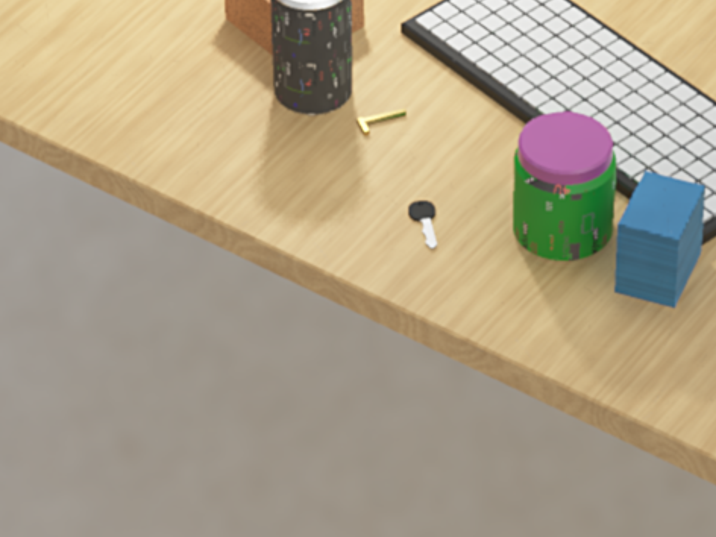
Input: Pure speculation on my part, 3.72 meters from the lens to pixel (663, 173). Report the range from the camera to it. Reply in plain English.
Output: Its depth is about 3.07 meters.
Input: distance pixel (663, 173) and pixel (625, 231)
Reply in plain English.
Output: 0.14 meters or so.
